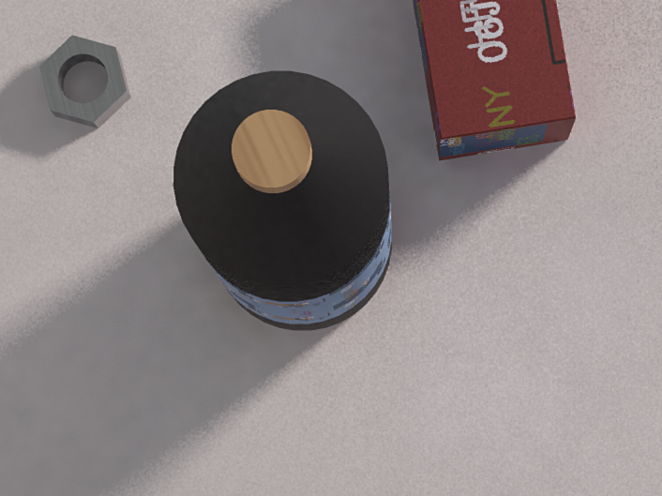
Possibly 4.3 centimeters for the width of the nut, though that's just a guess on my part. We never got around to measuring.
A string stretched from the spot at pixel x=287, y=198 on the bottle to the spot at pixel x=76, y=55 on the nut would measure 30.8 centimeters.
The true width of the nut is 4 centimeters.
